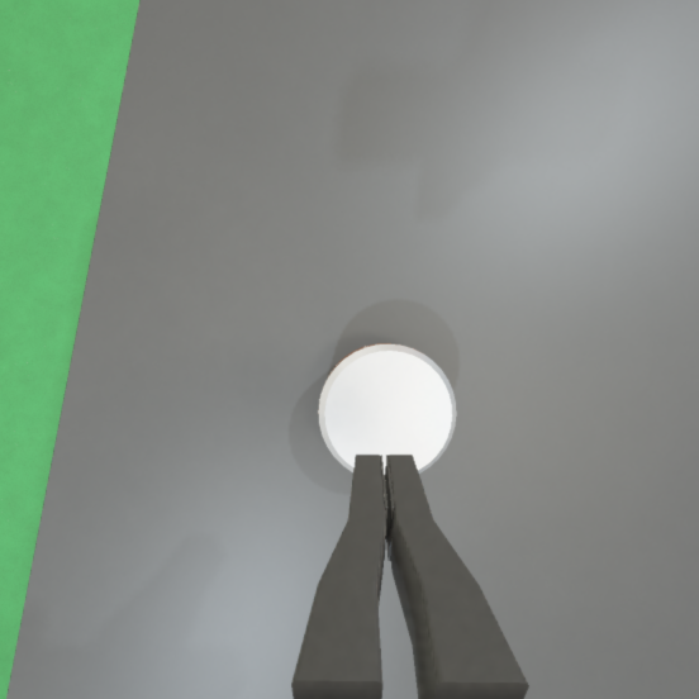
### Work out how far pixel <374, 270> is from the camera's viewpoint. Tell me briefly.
Around 26.1 centimetres.

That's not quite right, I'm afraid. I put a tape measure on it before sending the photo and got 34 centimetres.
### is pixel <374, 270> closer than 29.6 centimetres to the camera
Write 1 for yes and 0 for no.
0

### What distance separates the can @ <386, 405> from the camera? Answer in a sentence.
The camera is 29.7 centimetres from the can @ <386, 405>.

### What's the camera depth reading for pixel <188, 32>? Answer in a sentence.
It's 33.2 centimetres away.

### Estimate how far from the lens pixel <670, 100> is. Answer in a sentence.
The camera is 34.1 centimetres from pixel <670, 100>.

